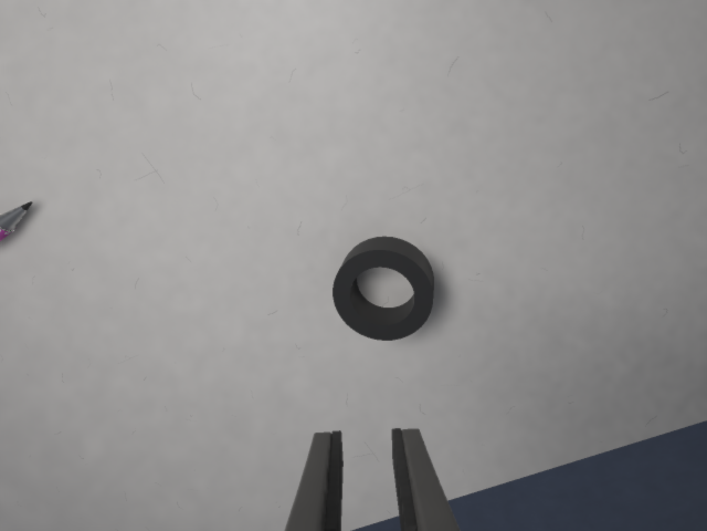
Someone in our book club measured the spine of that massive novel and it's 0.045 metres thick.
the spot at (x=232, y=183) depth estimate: 0.241 metres.
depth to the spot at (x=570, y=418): 0.259 metres.
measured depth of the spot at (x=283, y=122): 0.224 metres.
